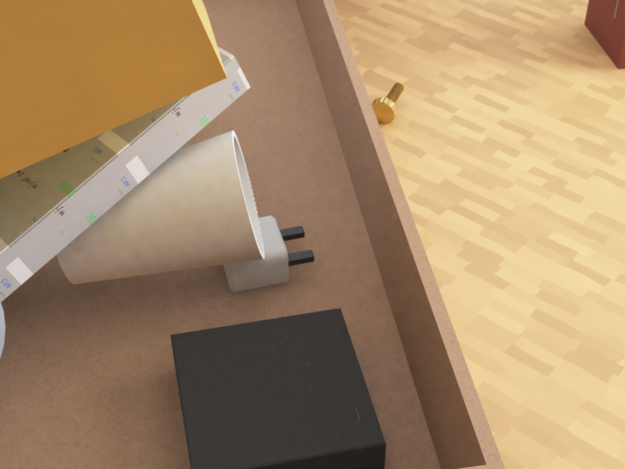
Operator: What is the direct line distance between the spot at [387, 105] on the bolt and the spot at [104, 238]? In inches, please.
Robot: 10
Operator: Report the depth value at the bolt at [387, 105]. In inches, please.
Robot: 28.2
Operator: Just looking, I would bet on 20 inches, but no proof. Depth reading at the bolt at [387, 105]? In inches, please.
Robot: 28.2
